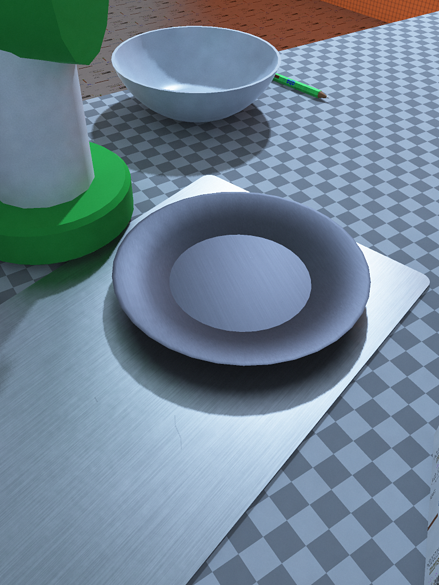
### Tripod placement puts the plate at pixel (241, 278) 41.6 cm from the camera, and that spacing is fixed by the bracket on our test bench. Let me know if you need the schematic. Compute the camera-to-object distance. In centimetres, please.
41.6 cm

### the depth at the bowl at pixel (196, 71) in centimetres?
66.5 cm

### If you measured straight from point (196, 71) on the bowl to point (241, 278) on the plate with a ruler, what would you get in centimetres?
36 cm

